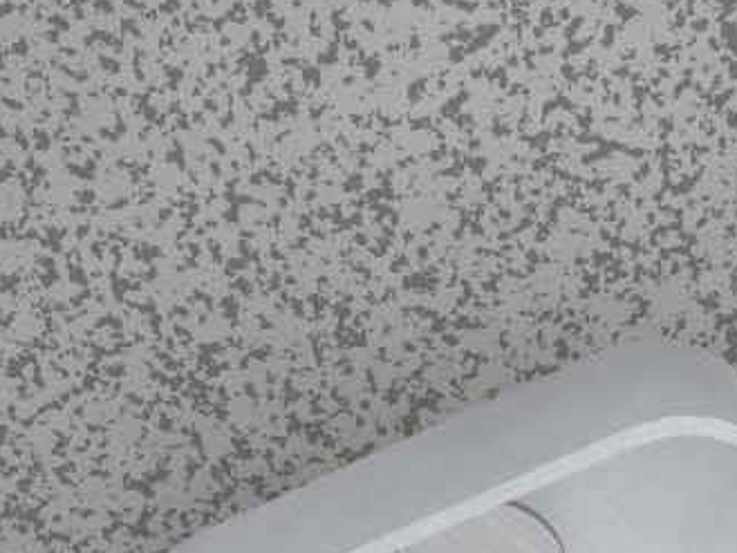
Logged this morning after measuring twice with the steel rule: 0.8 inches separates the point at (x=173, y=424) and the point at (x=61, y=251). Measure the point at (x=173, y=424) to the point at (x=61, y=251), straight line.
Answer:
0.8 inches.
